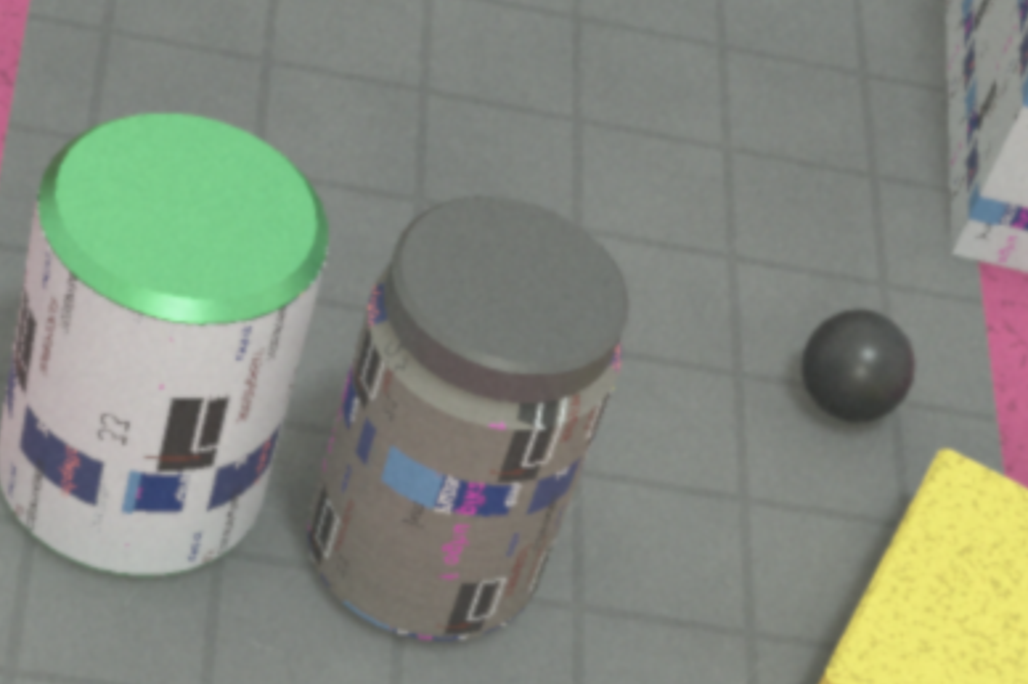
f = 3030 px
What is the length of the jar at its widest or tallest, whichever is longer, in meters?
about 0.124 m

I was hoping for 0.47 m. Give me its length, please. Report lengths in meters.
about 0.124 m

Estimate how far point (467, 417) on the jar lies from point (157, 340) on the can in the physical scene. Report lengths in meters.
about 0.08 m

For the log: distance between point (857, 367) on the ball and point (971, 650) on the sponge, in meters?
about 0.111 m

